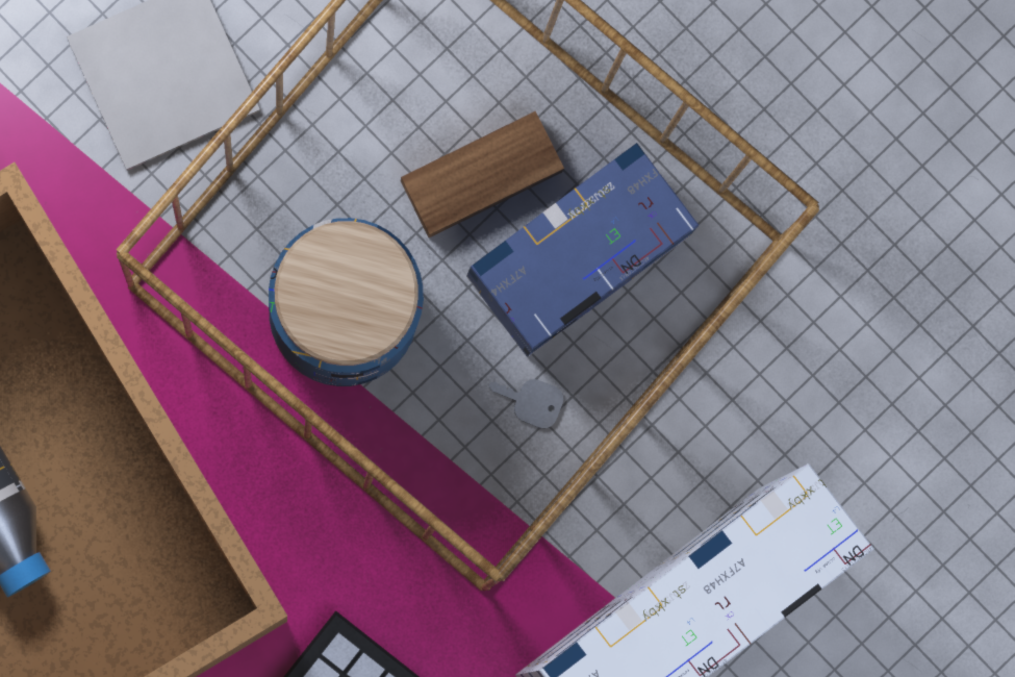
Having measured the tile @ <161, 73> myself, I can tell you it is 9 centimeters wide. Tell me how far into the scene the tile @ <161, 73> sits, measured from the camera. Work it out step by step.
True size = 9.0 cm, as given
Edge pixels: (97, 103), (229, 44)
Size in the image = sqrt((229 - 97)^2 + (103 - 44)^2) = 145 px
Focal length ≈ 5290 px
Distance from the camera = focal length * true size / size in the image = 5290 * 9.0 / 145 = 328.3 cm
